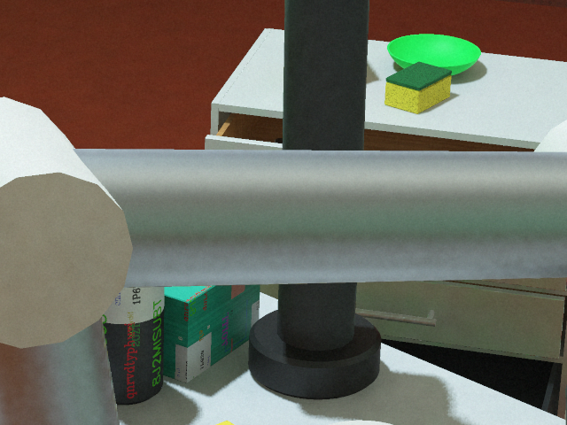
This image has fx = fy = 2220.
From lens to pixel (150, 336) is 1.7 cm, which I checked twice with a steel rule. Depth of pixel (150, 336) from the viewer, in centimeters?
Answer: I think there's been a mix-up: it looks like 176.3 cm, not 1.7 cm.
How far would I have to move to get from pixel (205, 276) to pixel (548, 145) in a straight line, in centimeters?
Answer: 26.1 cm
